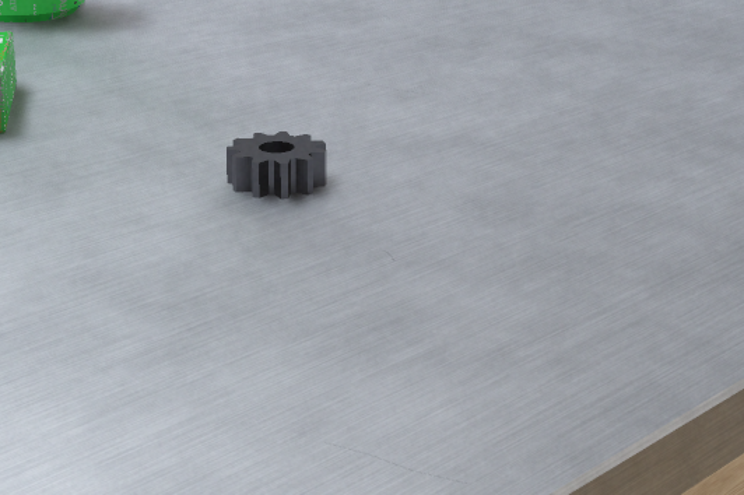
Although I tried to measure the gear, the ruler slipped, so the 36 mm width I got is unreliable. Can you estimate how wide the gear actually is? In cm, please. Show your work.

Distance from the camera ≈ 65.1 cm
Edge pixels: (227, 165), (325, 165)
Span in the image = 325 − 227 = 98 px
Focal length ≈ 1500 px
True span = distance from the camera × span in the image / focal length = 65.1 × 98 / 1500 = 4.3 cm
